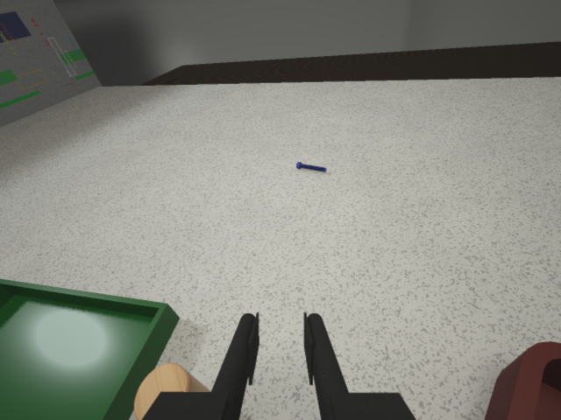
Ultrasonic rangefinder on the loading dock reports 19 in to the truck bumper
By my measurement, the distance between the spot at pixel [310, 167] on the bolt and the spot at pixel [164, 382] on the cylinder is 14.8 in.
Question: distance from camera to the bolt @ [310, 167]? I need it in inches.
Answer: 18.3 in

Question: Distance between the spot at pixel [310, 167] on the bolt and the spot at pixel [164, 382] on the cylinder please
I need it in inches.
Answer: 14.8 in

